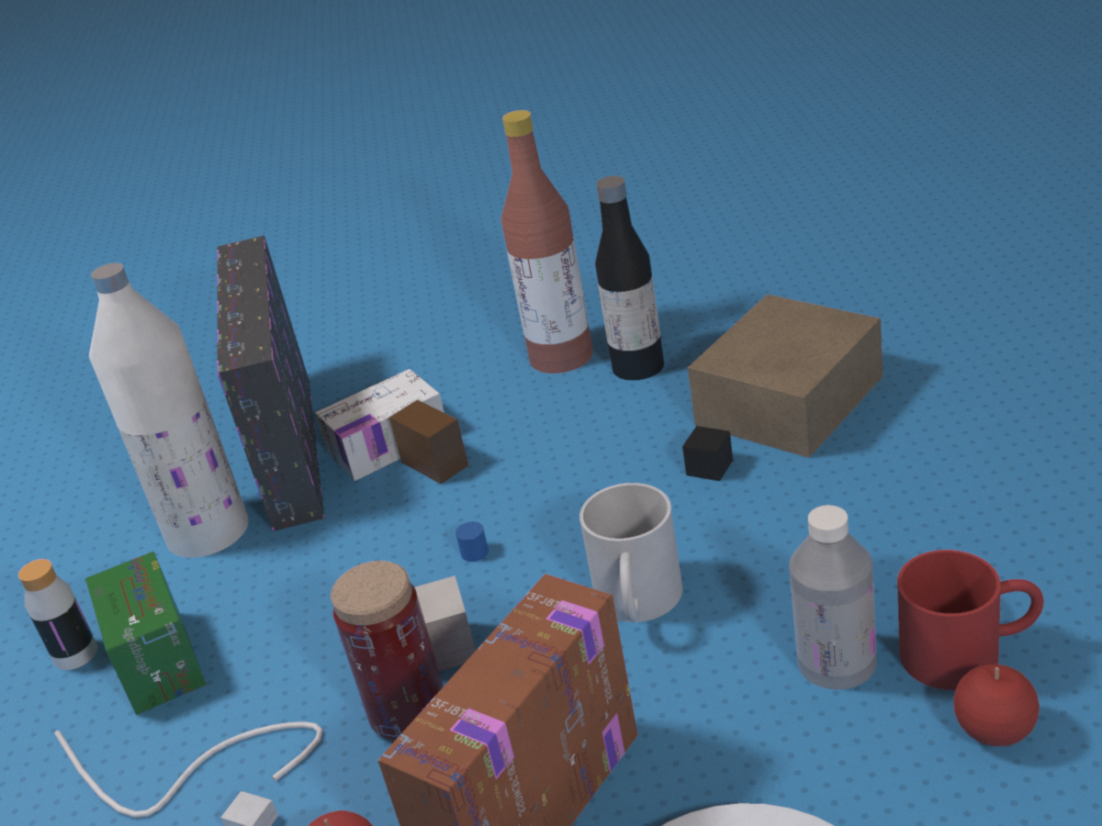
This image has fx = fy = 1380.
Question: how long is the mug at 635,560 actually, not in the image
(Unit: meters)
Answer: 0.123

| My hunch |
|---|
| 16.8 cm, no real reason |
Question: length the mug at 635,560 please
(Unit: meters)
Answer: 0.123

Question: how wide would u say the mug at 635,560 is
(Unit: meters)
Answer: 0.078

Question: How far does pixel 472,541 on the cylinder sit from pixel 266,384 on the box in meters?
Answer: 0.251

